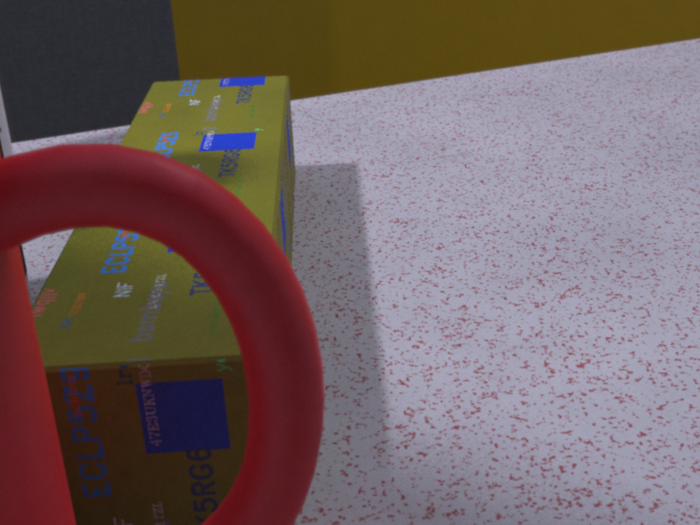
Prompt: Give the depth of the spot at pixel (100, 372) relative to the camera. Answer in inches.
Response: 6.9

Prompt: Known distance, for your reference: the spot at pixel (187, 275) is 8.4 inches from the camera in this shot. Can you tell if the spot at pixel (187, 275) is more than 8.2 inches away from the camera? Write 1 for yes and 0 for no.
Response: 1

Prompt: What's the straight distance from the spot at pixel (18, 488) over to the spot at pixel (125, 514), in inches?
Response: 2.7

